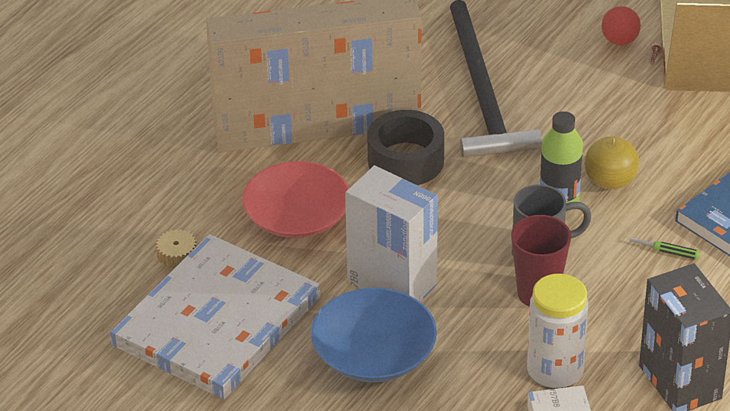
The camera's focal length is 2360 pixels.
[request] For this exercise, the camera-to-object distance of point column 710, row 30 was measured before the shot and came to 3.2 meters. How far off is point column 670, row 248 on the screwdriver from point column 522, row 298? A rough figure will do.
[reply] It comes to 0.2 meters.
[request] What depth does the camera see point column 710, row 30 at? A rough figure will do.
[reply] Using the given value, 3.2 meters.
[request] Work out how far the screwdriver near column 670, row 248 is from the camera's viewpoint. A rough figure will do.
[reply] The depth is 3.1 meters.
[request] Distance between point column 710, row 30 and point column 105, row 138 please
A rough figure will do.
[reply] I get 0.8 meters.
